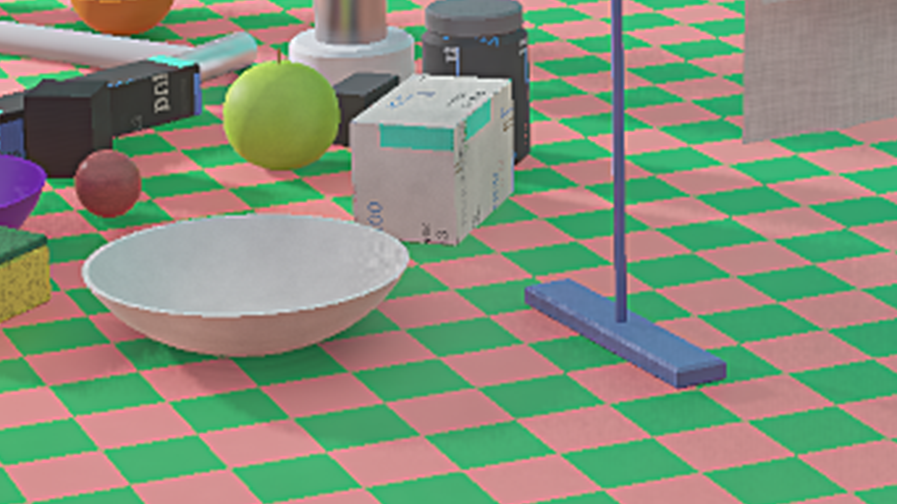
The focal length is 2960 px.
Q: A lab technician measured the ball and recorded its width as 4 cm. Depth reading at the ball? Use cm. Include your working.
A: Actual span ≈ 4.0 cm (as stated)
Endpoints: (74, 183), (140, 183)
Apparent span = 140 − 74 = 66 px
Depth = focal length × actual span ÷ apparent span = 2960 × 4.0 ÷ 66 = 179.4 cm
